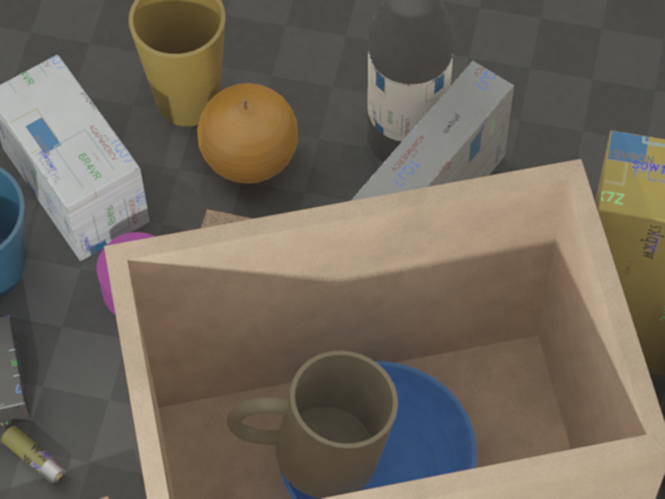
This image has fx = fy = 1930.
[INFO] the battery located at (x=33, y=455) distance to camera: 133 cm
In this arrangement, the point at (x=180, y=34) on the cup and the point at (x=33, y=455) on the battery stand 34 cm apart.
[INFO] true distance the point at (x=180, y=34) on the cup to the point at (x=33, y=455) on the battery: 34 cm
